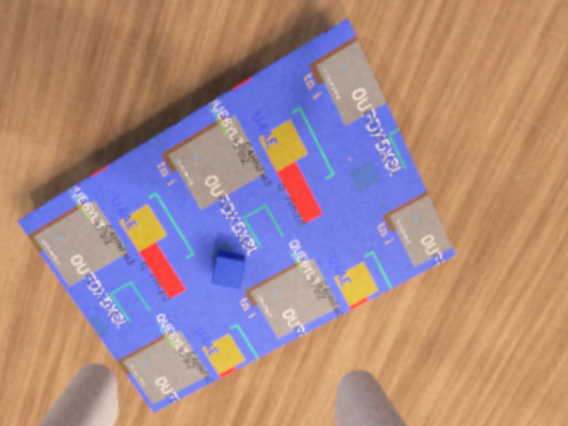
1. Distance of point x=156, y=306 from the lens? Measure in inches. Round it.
Around 10 inches.
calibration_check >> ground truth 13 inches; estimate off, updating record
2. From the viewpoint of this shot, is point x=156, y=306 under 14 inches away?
Yes.
